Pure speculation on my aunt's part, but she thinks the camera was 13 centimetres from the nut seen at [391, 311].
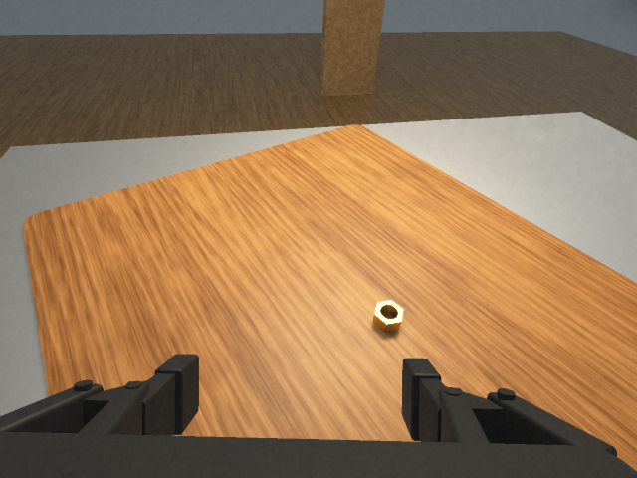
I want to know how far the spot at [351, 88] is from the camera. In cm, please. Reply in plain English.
The camera sees the spot at [351, 88] at a depth of 267.9 centimetres.

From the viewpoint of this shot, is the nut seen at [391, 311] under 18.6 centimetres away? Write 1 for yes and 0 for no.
0

